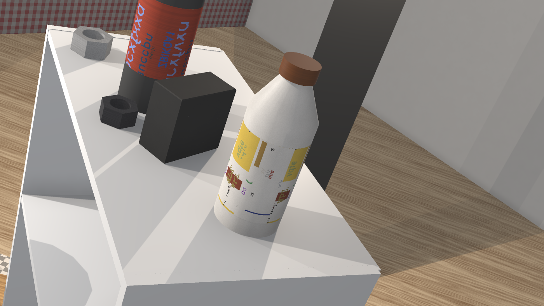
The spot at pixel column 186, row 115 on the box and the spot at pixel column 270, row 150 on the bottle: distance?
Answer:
About 0.111 m.
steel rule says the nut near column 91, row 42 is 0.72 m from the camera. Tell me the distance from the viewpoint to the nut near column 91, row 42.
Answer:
0.72 m.
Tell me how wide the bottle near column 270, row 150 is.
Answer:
About 0.056 m.
